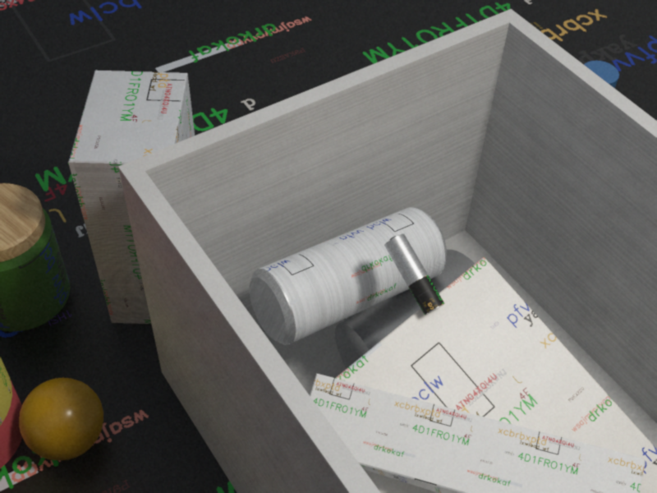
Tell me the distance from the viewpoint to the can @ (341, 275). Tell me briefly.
About 58.1 cm.
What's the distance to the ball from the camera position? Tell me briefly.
It's about 60.2 cm away.
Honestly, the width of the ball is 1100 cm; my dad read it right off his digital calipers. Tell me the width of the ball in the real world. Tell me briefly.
It looks closer to 5.5 cm, so I'd double-check that 1100 cm.
